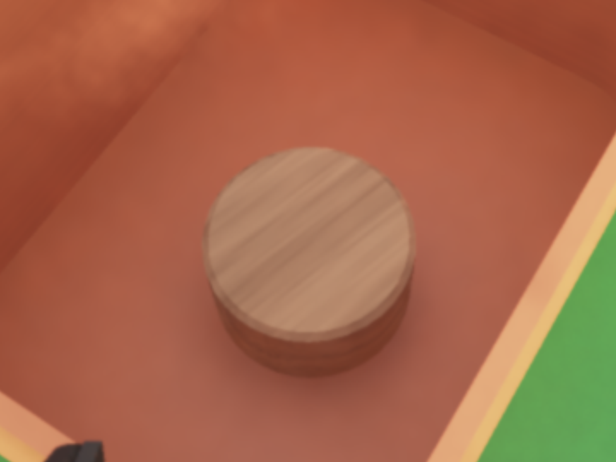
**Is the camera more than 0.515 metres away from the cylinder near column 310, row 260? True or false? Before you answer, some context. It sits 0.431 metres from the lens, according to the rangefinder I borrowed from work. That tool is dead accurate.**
false

